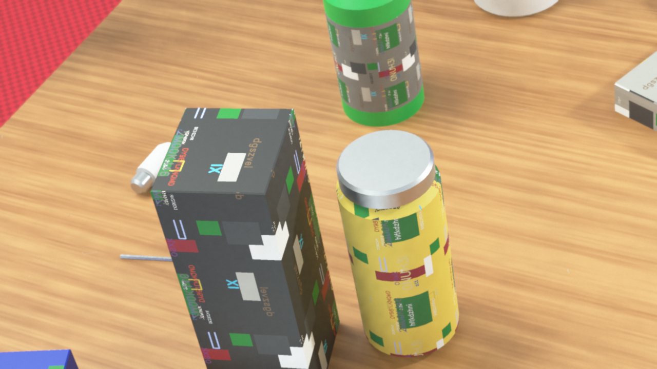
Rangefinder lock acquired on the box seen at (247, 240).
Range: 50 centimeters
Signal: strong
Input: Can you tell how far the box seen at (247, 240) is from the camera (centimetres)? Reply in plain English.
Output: 50 centimeters from the camera.
